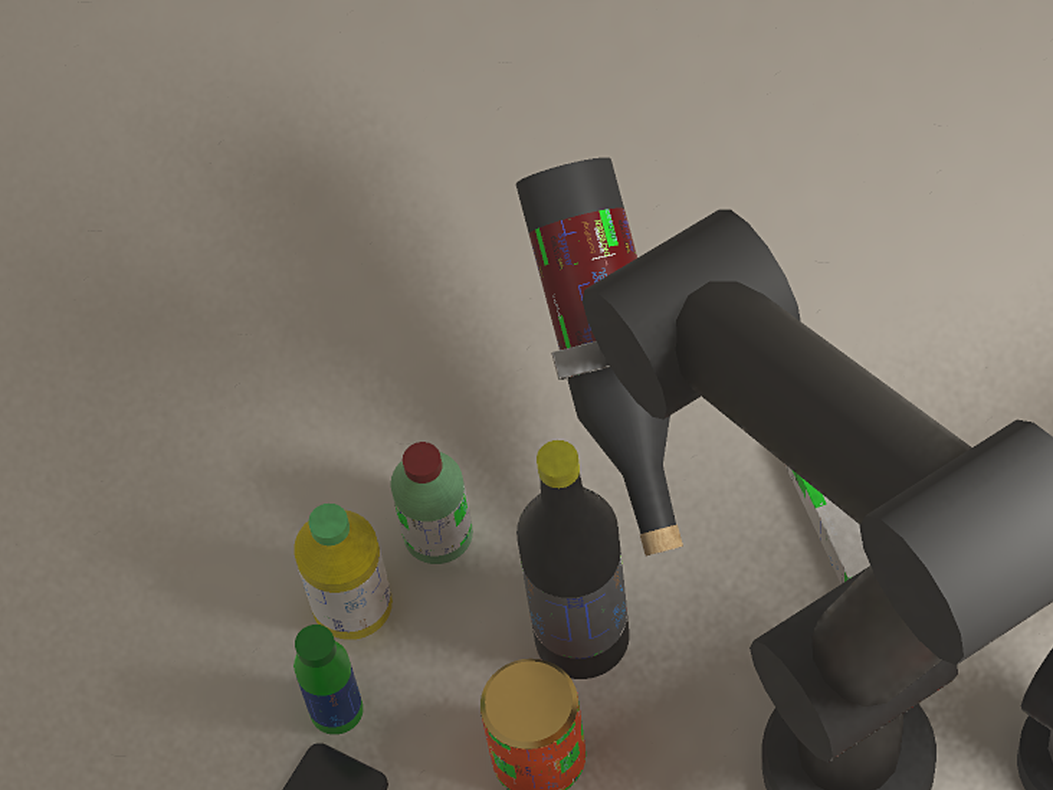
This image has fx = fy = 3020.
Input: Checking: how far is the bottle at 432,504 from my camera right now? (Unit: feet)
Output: 7.8 feet
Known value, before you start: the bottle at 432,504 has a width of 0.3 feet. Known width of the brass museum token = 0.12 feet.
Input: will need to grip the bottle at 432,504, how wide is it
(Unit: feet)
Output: 0.3 feet
